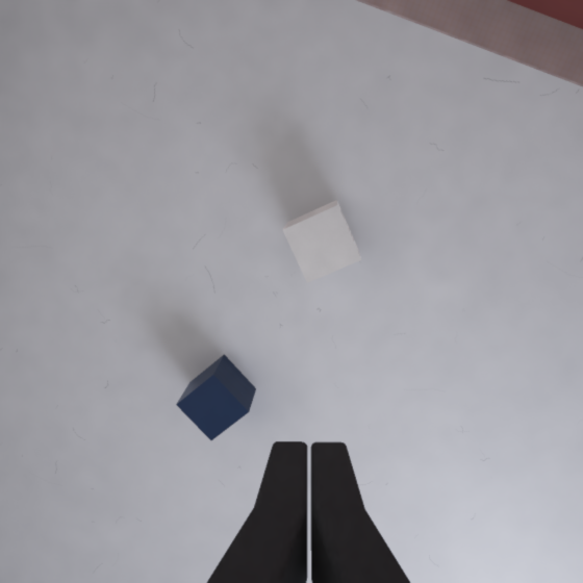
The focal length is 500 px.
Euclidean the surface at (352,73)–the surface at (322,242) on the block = 14 cm
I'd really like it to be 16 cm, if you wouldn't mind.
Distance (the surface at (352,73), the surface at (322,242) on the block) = 14 cm
